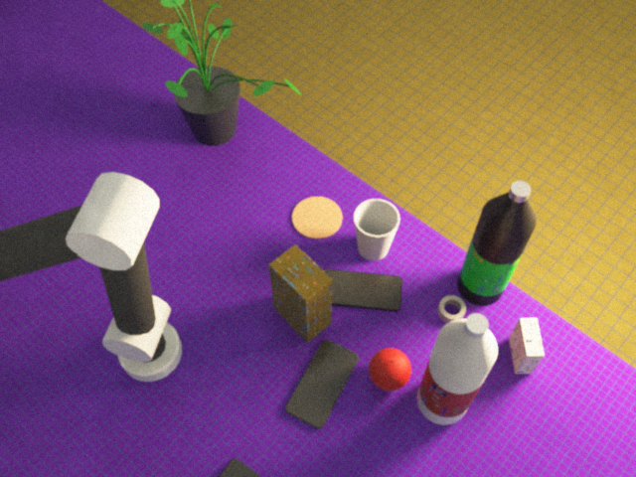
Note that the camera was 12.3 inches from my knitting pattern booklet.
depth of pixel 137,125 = 59.4 inches
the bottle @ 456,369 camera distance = 37.3 inches
